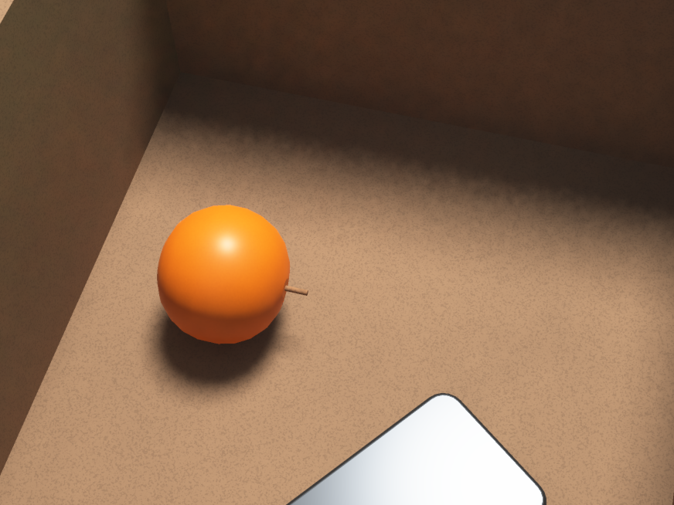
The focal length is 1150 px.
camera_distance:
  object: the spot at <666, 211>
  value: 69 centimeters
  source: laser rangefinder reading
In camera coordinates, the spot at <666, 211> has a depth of 69 centimeters.
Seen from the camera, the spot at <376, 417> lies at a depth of 62 centimeters.
